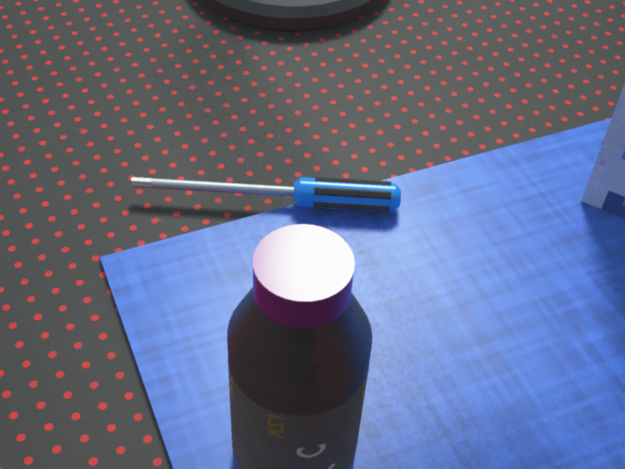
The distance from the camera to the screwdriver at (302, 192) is 430 mm.
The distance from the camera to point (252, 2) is 536 mm.
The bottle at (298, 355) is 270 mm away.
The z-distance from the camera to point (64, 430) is 358 mm.
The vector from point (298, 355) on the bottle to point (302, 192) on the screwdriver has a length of 174 mm.
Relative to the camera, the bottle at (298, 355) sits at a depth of 270 mm.
